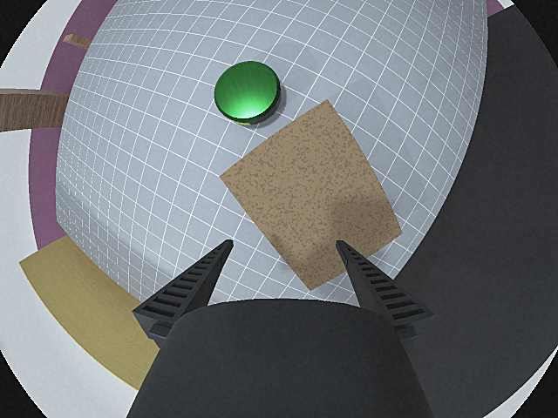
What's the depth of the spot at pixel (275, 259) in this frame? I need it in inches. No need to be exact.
12 in.
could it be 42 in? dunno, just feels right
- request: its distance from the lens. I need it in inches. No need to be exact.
12 in.
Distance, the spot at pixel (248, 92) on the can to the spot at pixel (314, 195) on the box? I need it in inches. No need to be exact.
6 in.
